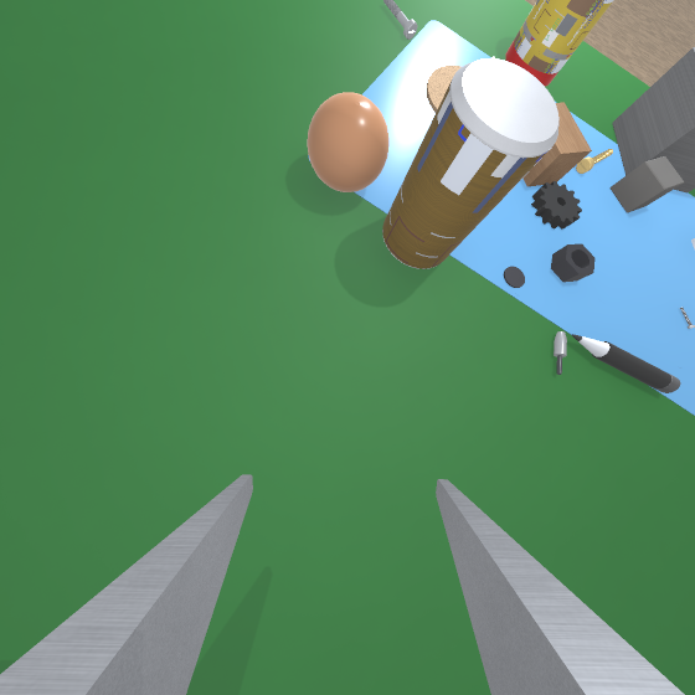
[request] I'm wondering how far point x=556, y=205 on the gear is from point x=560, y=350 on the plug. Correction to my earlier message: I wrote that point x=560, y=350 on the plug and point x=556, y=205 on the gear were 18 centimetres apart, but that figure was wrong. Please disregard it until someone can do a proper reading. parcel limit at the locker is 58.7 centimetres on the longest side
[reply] 16 centimetres
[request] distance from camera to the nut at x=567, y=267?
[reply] 27.9 centimetres
